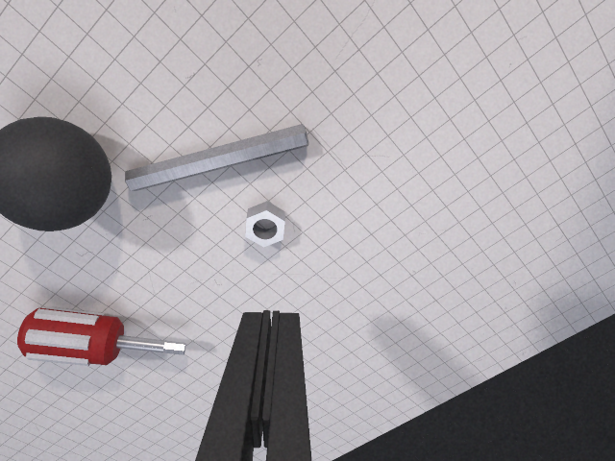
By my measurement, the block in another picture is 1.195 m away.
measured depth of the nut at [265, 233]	0.188 m.
